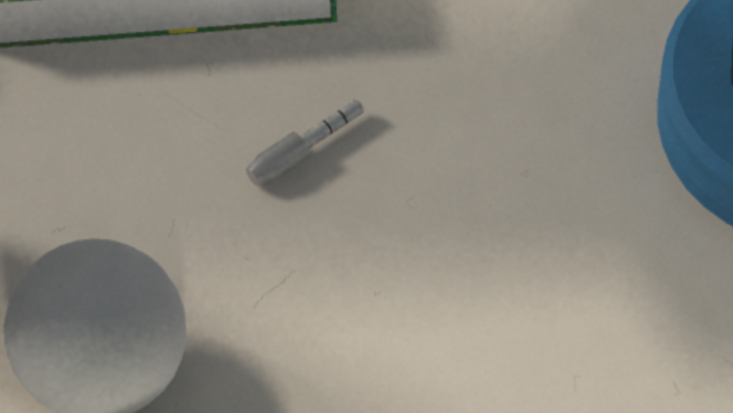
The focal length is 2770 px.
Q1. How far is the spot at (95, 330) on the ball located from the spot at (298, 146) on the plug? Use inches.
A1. Roughly 5.5 in

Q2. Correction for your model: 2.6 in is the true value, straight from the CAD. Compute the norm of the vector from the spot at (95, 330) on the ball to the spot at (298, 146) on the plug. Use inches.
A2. 2.6 in

